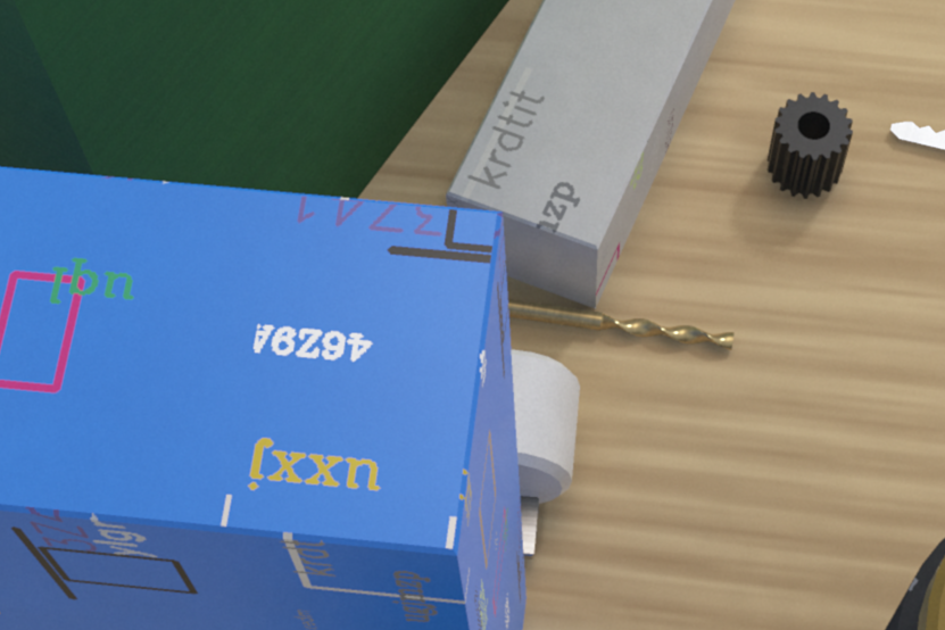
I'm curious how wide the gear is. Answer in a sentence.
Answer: The gear has a width of 0.9 inches.
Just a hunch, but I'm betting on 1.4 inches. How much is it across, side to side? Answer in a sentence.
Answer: The width of the gear is 0.9 inches.
